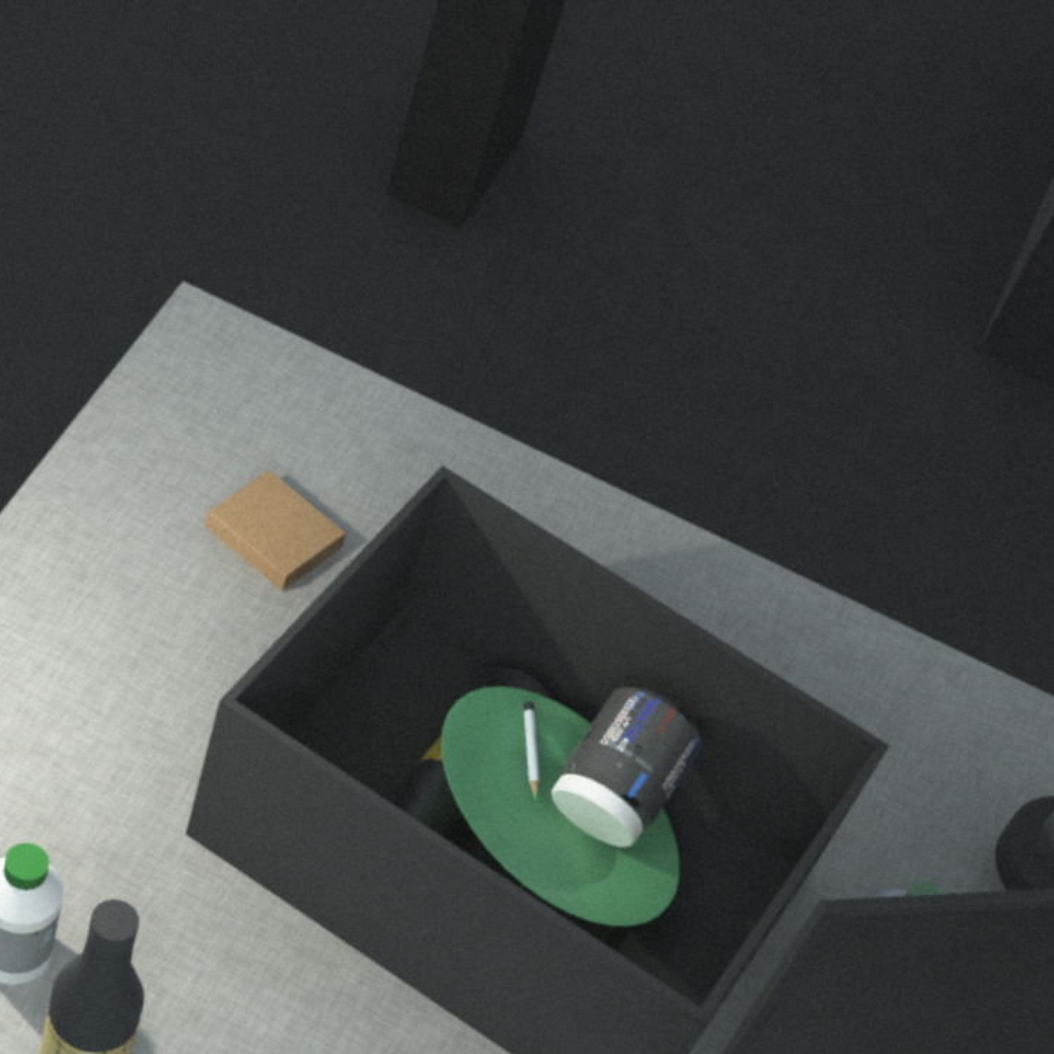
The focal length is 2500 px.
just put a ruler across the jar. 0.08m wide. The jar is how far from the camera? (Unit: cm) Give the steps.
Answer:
True span ≈ 8.0 cm (given)
Edge pixels: (584, 737), (671, 795)
Apparent span = √((671 - 584)² + (795 - 737)²) = 105 px
Depth = focal length × true span / apparent span = 2500 × 8.0 / 105 = 190.5 cm
